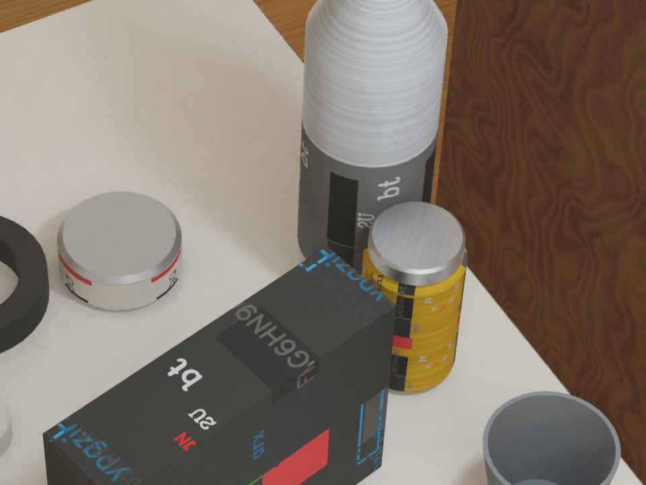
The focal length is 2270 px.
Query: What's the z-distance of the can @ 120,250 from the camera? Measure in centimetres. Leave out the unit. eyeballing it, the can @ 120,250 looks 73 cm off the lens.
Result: 154
